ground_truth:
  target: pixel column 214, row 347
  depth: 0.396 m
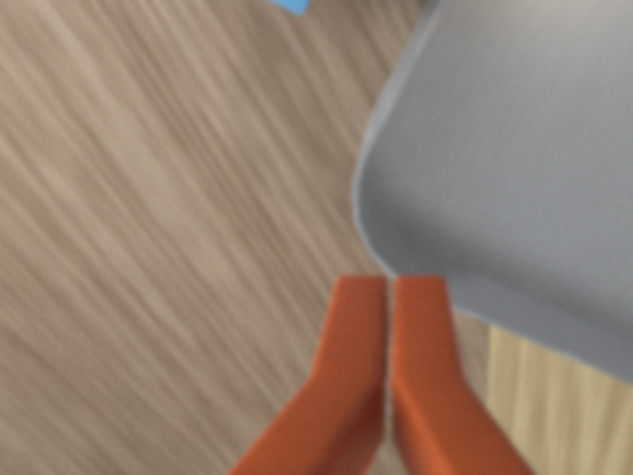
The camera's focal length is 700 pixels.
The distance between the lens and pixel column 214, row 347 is 0.396 m.
